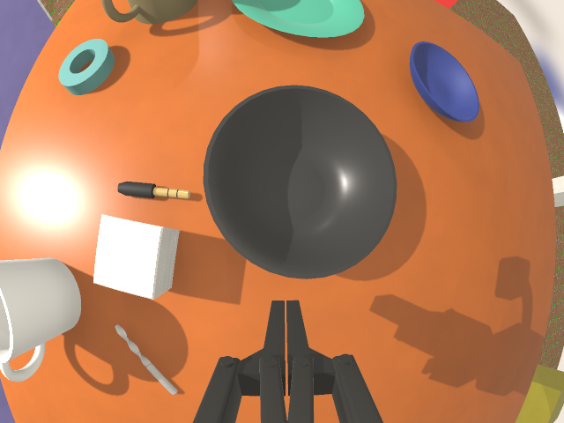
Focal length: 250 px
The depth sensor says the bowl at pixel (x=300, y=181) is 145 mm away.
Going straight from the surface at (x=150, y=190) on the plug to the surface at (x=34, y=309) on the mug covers 91 mm.
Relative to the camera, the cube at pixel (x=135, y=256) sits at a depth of 98 mm.
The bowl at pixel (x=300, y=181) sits 145 mm from the camera.
